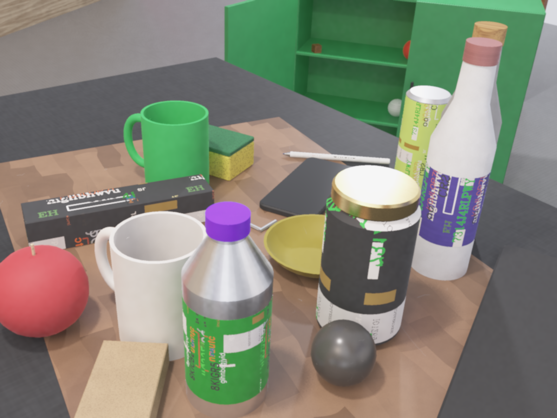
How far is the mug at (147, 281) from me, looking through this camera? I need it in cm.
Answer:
About 46.8 cm
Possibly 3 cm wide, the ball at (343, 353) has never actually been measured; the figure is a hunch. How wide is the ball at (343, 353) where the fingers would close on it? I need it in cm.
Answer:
About 5 cm
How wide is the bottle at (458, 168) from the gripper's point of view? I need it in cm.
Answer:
About 5.8 cm
